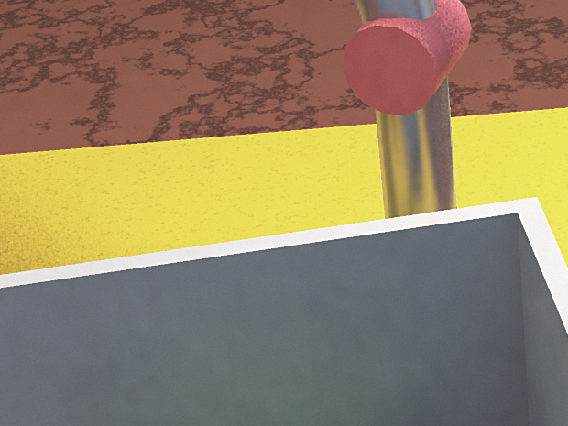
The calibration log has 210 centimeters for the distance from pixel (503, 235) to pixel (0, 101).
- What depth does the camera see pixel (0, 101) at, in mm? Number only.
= 3046
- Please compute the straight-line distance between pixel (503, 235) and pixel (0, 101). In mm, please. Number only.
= 2100
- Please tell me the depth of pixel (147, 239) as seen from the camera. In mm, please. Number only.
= 1403
